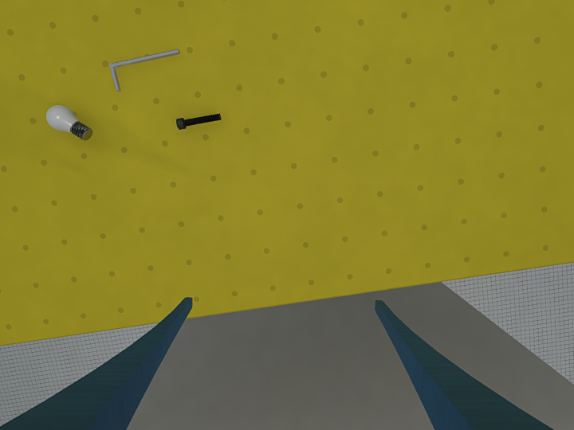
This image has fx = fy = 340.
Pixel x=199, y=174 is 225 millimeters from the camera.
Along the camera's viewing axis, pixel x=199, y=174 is 225 millimeters out.
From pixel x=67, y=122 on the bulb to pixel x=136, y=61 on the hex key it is 56 millimeters.
